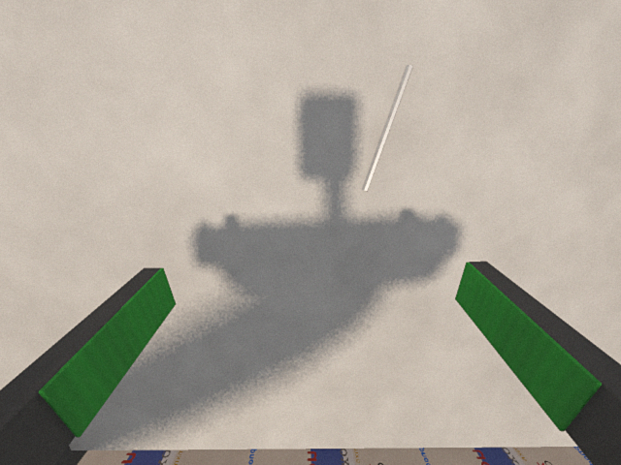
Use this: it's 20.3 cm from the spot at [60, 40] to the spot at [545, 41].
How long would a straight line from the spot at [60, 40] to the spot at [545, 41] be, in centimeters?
20.3 cm
